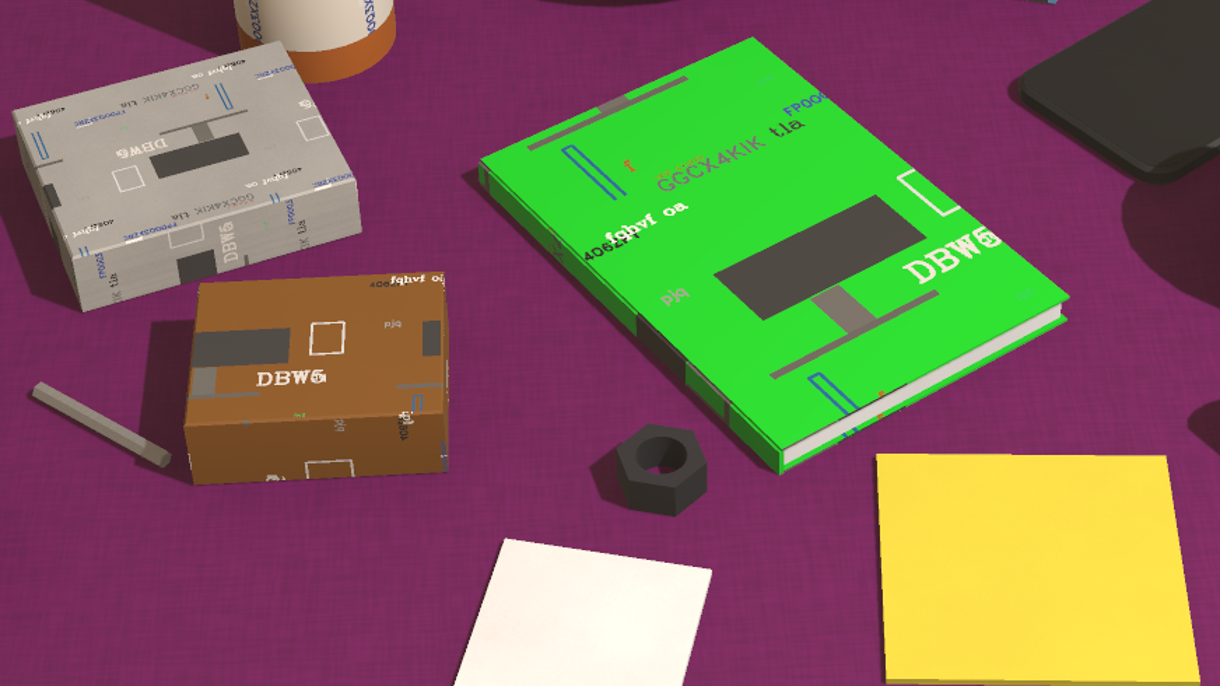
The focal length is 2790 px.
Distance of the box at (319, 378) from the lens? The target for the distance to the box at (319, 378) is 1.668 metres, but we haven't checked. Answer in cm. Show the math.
Physical size ≈ 8.3 cm
Opposite edges: (188, 384), (448, 371)
Size in pixels = √((448 - 188)² + (384 - 371)²) = 260 px
Depth = focal length · physical size / size in pixels = 2790 · 8.3 / 260 = 89.1 cm
